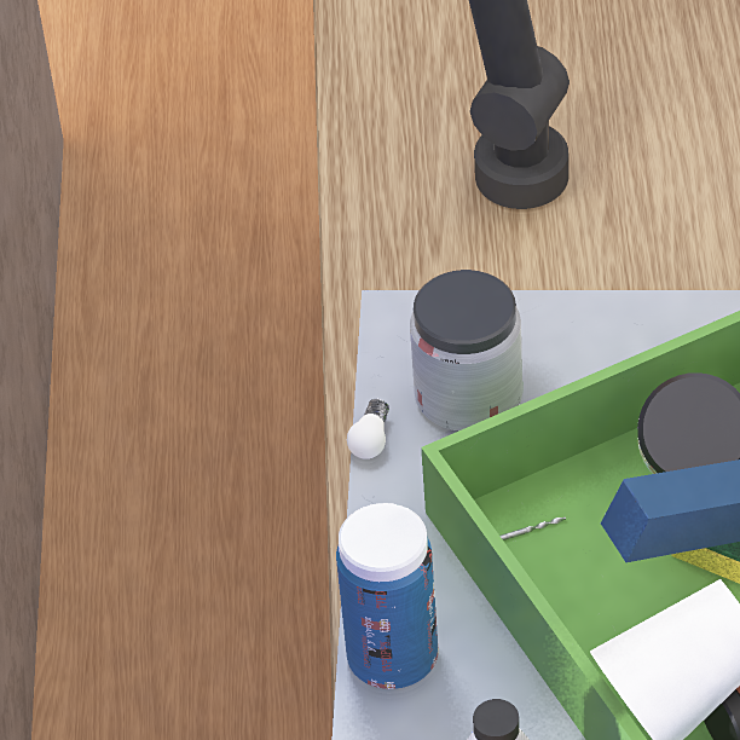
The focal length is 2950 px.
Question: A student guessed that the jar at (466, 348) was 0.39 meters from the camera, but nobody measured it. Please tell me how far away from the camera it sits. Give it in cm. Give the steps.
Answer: Real size ≈ 8.2 cm
Endpoints: (411, 352), (521, 347)
Apparent size = √((521 - 411)² + (352 - 347)²) = 110 px
Distance from the camera = focal length × real size / apparent size = 2950 × 8.2 / 110 = 219.9 cm
